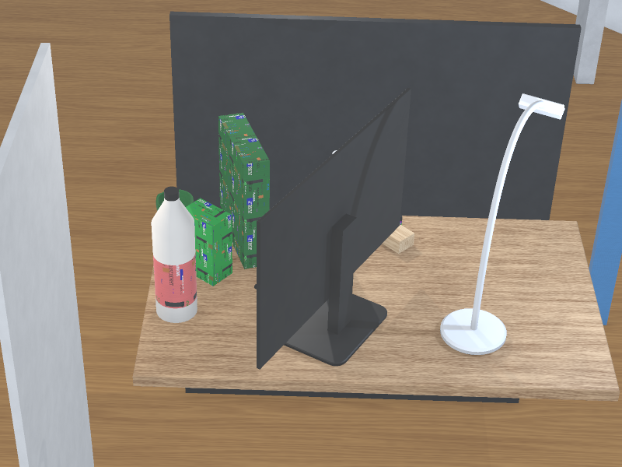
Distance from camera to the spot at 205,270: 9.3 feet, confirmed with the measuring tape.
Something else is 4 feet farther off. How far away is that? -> It works out to 13.3 feet.
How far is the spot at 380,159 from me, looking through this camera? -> The depth is 8.7 feet.
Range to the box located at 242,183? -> It's 9.1 feet away.
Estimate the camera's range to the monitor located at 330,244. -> 8.5 feet from the camera.
